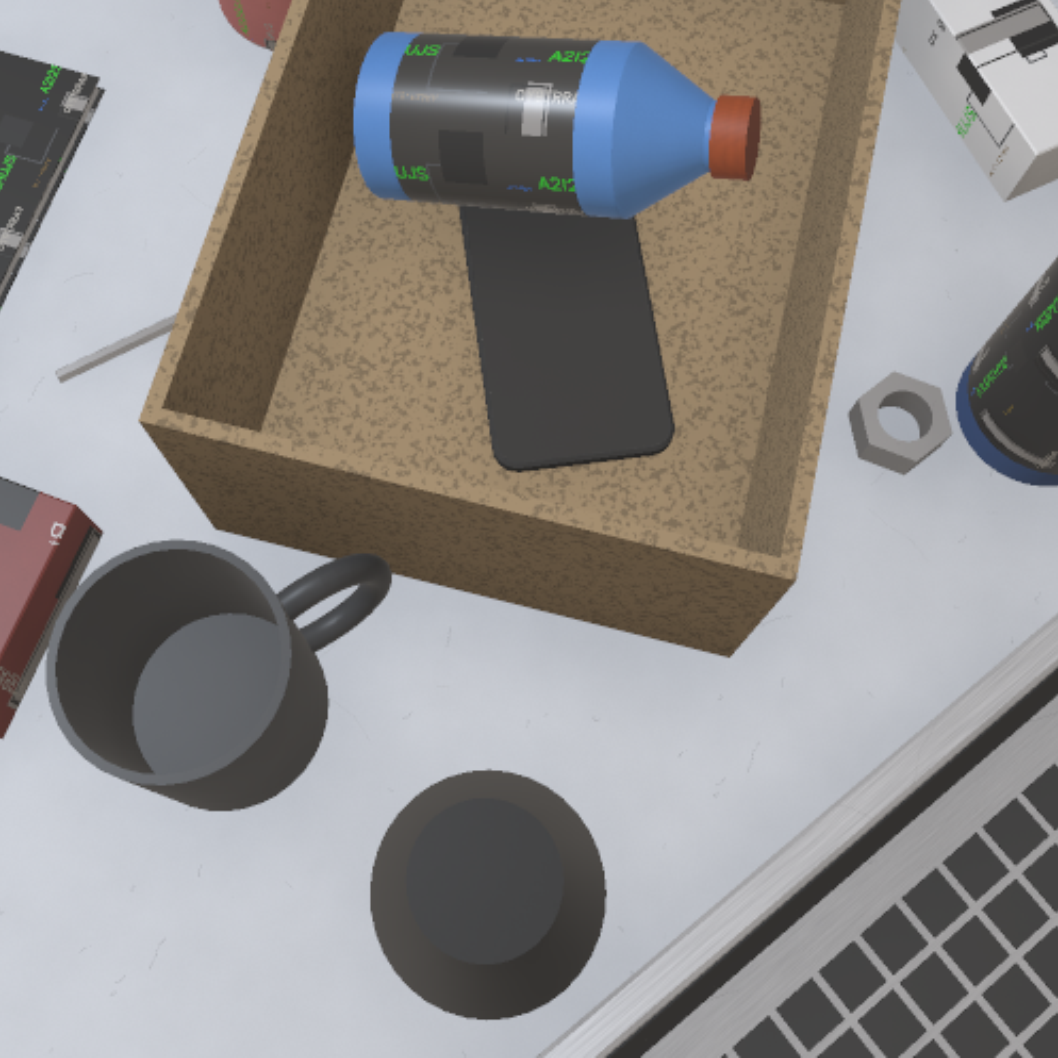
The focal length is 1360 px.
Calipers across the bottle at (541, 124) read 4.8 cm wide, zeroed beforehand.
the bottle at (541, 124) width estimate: 4.8 cm
